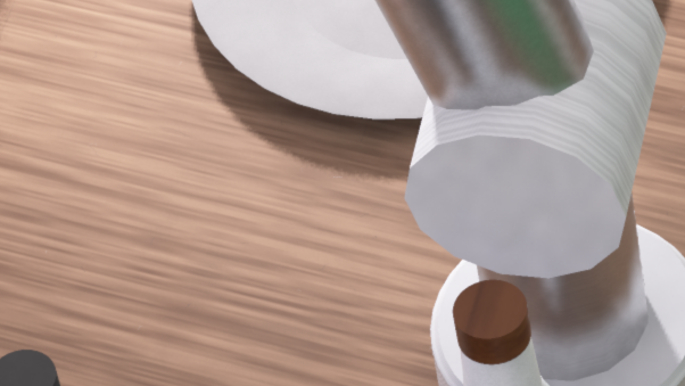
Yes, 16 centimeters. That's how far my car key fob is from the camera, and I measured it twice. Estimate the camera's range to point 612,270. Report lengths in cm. approx. 222 centimeters
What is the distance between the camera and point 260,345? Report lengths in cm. approx. 234 centimeters
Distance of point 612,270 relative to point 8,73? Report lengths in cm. approx. 39 centimeters
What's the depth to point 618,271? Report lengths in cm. approx. 222 centimeters
